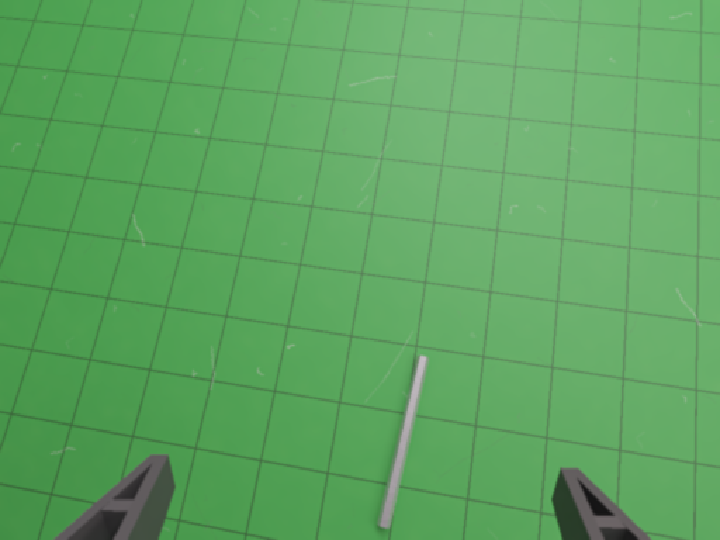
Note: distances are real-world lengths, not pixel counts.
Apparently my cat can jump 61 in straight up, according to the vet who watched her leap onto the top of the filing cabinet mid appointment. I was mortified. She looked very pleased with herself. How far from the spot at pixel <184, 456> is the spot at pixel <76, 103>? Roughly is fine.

about 6 in

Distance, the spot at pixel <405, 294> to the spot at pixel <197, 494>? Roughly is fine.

about 4 in

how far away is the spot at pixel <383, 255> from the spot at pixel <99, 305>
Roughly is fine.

about 5 in

